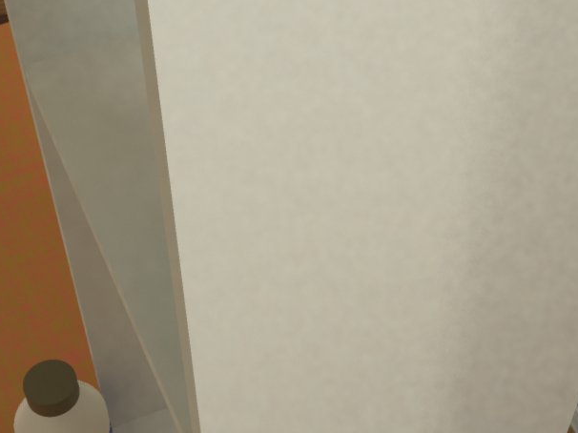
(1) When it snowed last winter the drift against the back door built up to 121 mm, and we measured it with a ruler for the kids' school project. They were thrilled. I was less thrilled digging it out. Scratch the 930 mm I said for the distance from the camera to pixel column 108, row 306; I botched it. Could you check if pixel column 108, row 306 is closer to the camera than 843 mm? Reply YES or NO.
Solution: YES
